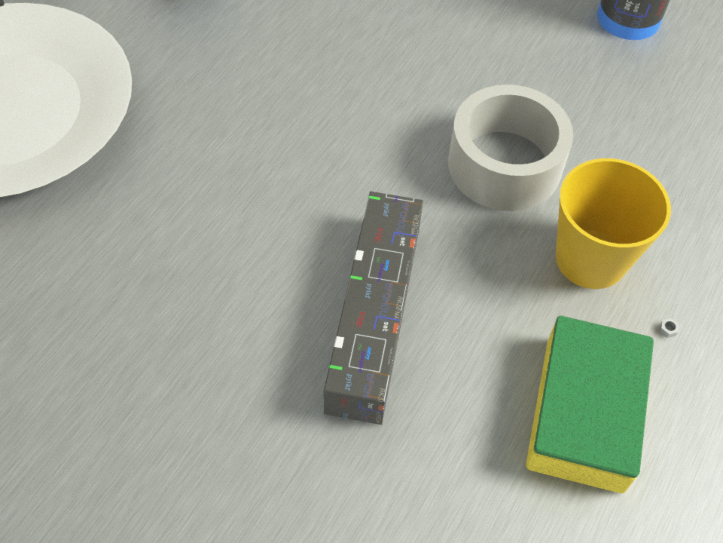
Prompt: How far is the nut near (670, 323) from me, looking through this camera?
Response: Roughly 736 millimeters

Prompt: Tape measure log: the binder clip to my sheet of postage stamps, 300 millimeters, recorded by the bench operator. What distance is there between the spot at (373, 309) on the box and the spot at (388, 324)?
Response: Roughly 17 millimeters

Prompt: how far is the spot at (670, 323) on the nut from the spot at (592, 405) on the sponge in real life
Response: Roughly 123 millimeters

